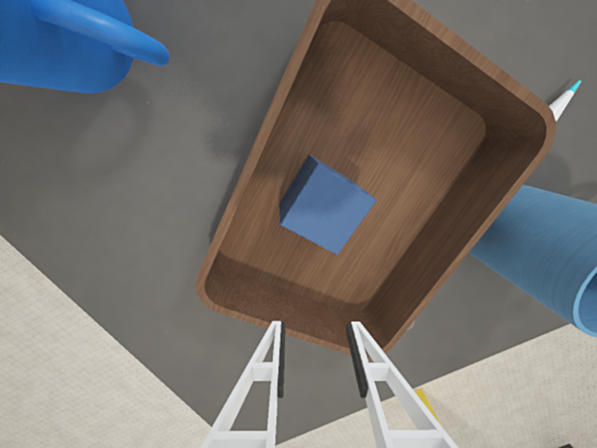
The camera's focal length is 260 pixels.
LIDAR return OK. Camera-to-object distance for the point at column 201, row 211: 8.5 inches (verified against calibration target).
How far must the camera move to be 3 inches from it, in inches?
5.5 inches

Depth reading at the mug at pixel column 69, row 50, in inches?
around 4.9 inches

